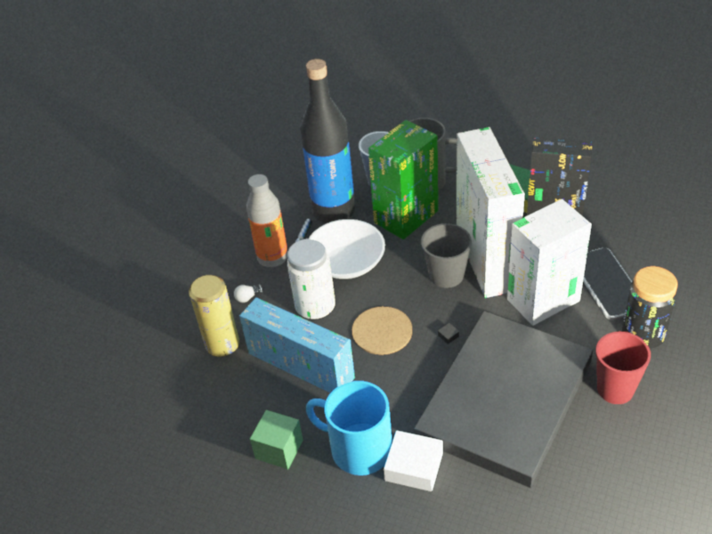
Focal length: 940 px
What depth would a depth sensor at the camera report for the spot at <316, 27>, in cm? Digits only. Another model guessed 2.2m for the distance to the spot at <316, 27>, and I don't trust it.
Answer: 207
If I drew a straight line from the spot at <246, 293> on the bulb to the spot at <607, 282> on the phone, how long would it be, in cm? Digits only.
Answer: 57
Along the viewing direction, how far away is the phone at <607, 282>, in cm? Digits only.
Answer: 148
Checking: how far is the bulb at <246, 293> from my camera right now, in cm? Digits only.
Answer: 150
